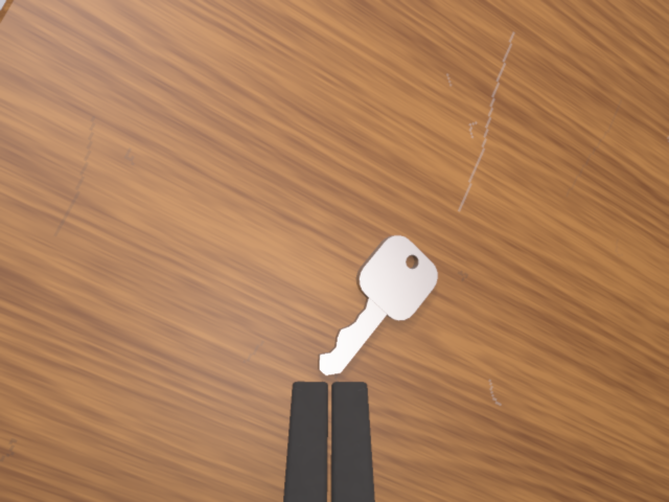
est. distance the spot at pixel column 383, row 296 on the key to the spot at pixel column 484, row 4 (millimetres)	91
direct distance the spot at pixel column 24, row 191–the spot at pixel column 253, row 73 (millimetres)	63
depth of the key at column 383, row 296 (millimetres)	170
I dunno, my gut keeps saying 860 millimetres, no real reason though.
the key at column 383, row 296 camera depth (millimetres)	170
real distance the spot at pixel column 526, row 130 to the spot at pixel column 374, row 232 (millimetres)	58
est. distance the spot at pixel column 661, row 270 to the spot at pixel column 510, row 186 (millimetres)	62
